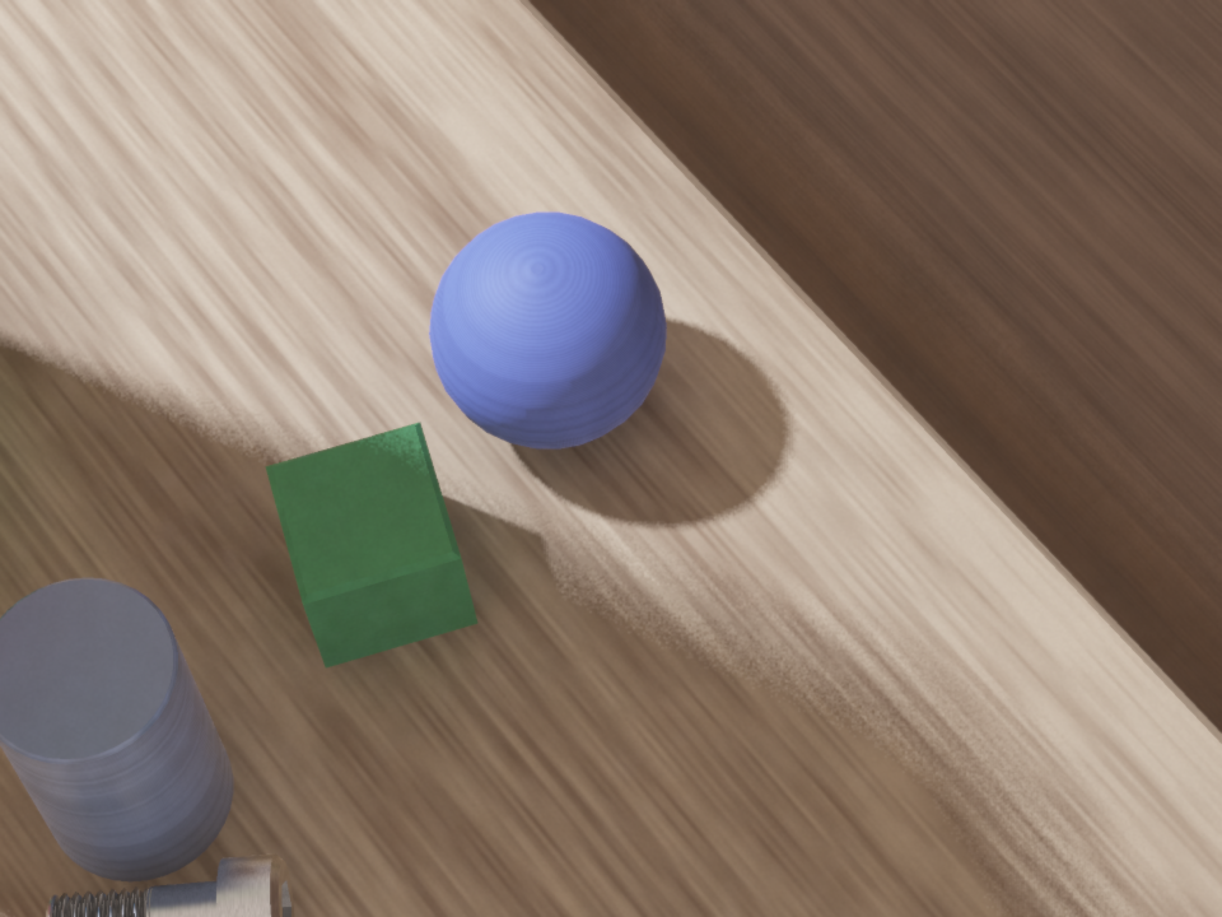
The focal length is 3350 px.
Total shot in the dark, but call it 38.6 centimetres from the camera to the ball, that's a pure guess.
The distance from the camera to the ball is 54.3 centimetres.
